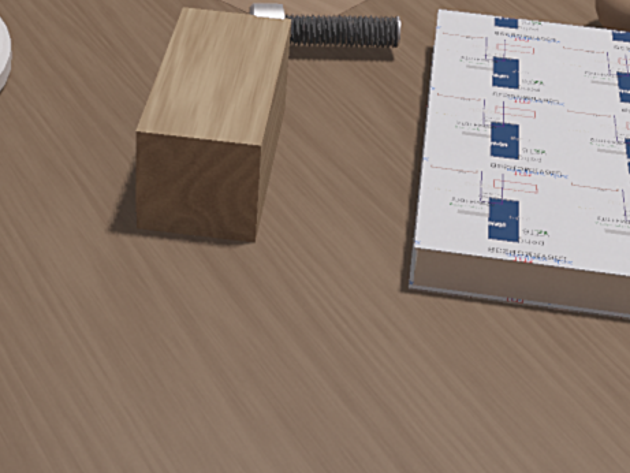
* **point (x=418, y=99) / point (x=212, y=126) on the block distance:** 15 centimeters.
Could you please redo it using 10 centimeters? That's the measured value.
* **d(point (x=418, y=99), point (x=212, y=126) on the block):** 10 centimeters.
